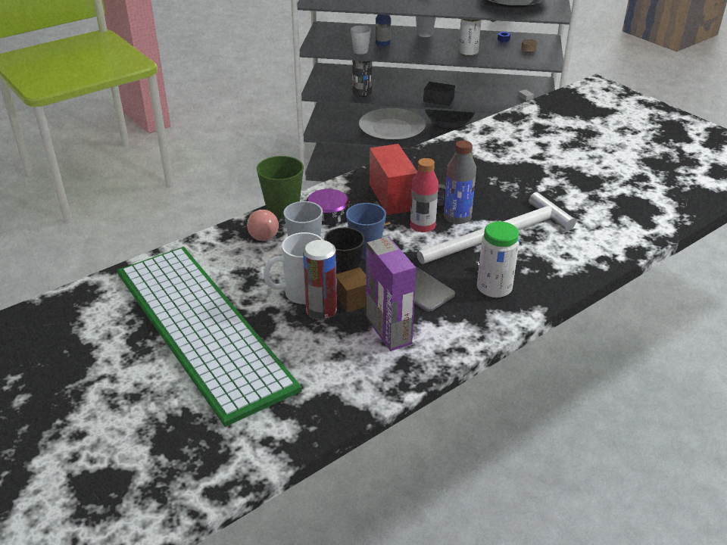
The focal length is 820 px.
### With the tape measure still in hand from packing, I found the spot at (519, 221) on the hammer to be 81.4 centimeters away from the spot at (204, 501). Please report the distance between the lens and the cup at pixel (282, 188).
156.8 centimeters.

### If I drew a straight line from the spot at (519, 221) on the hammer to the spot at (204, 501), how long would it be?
81.4 centimeters.

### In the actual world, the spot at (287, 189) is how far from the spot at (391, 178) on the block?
20.3 centimeters.

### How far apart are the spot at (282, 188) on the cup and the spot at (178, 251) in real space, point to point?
23 centimeters.

